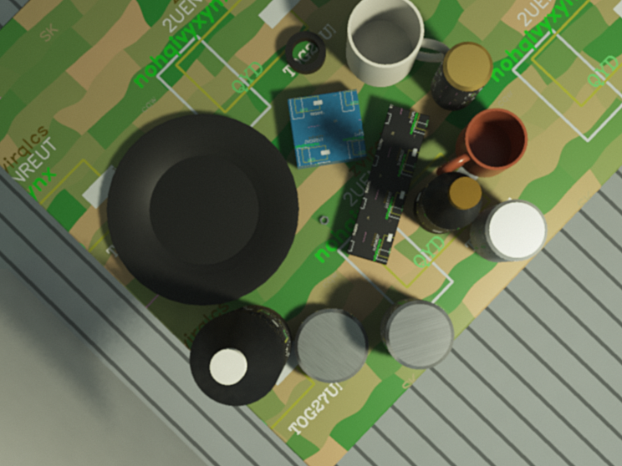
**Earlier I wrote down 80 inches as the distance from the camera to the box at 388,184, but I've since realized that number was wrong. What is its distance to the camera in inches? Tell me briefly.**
Approximately 44.4 inches.

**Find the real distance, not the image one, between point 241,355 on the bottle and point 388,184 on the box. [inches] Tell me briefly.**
approx 13.8 inches

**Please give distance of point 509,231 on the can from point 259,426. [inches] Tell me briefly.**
About 45.3 inches apart.

